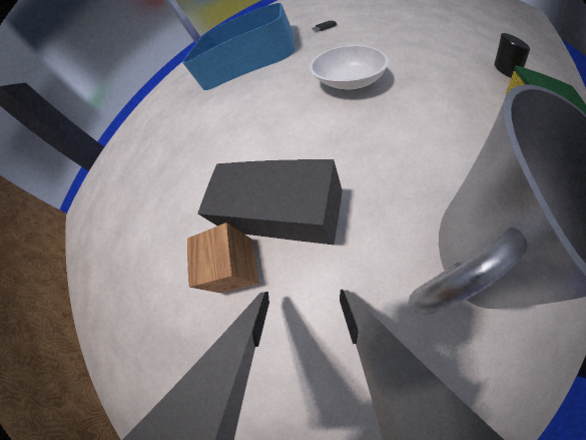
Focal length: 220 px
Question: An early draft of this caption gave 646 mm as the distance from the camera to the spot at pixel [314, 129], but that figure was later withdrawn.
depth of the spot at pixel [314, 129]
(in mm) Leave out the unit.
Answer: 182

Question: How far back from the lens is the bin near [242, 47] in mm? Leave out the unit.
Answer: 231

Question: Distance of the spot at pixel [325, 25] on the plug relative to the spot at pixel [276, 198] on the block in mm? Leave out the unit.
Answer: 335

